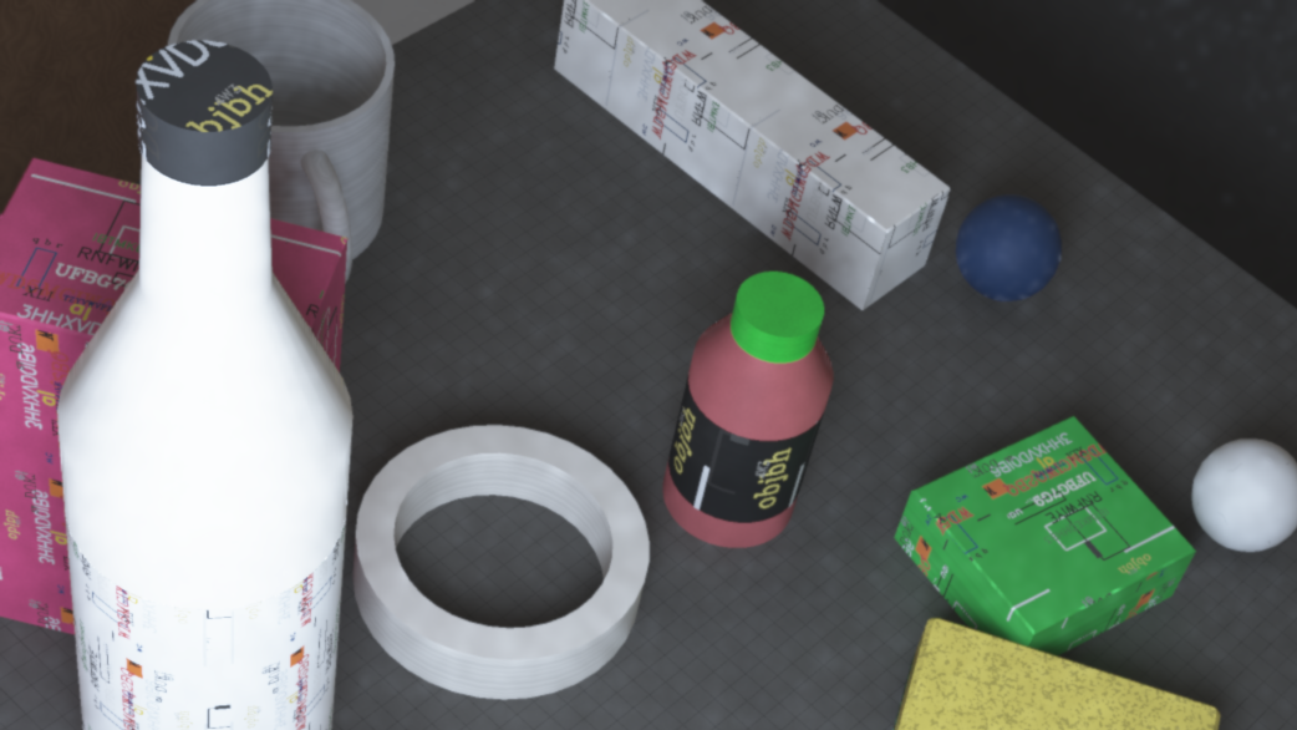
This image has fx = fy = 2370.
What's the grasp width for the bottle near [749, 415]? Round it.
That'd be about 0.05m.

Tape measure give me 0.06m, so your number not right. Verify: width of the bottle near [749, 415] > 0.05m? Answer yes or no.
Yes.

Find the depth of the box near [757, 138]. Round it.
The camera is 1.17m from the box near [757, 138].

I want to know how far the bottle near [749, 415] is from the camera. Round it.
1.01m from the camera.

